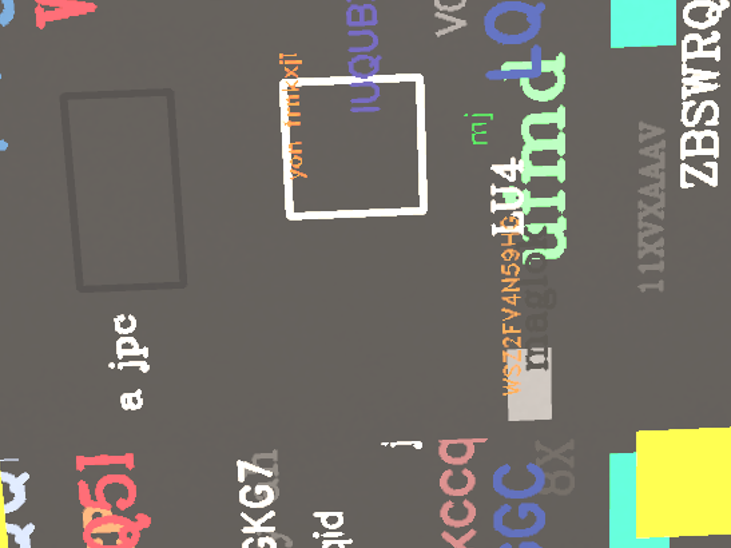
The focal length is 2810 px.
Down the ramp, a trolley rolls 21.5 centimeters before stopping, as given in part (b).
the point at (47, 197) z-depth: 25.9 centimeters
